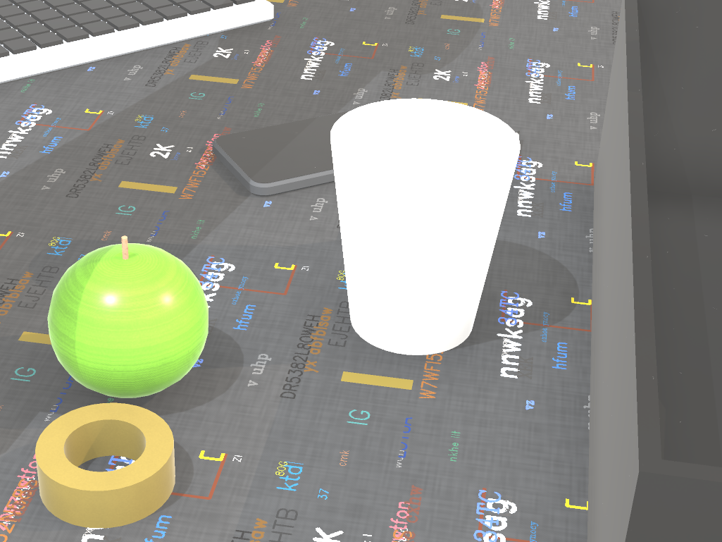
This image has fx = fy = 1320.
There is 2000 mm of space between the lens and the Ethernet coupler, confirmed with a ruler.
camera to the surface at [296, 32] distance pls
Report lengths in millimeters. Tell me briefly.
Somewhere near 945 mm.
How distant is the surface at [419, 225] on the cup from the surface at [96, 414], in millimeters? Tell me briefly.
approx 157 mm
